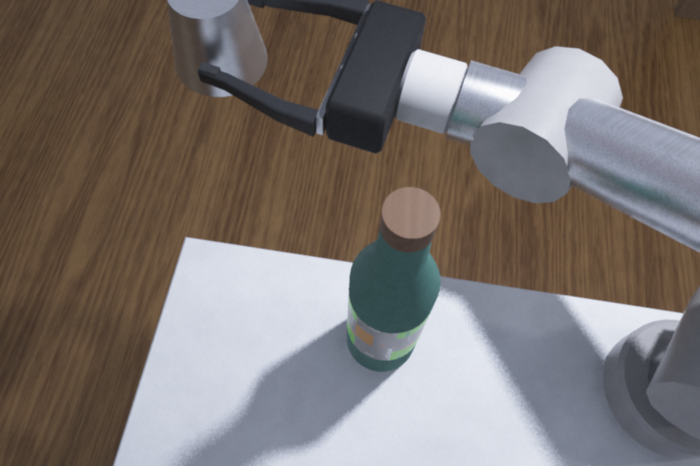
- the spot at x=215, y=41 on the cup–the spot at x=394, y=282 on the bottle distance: 24.8 centimeters
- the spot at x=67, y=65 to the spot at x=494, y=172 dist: 169.7 centimeters
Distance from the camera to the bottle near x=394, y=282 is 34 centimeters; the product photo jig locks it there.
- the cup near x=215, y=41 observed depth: 45.2 centimeters
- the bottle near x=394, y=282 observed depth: 34 centimeters
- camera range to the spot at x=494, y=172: 45.8 centimeters
